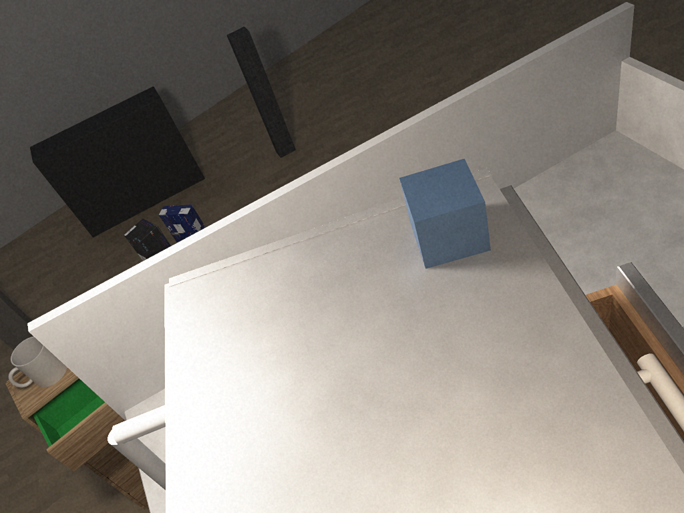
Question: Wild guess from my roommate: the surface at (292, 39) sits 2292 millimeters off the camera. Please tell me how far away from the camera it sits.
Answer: ~3844 millimeters

